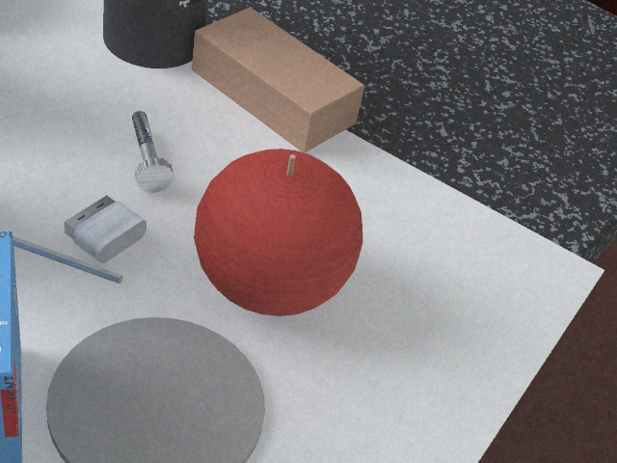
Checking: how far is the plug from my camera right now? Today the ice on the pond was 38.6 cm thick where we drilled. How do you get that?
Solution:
True size ≈ 3.0 cm
Edge pixels: (79, 245), (131, 210)
Size in pixels = √((131 - 79)² + (245 - 210)²) = 63 px
Focal length ≈ 1020 px
Distance from the camera = focal length × true size / size in pixels = 1020 × 3.0 / 63 = 48.6 cm
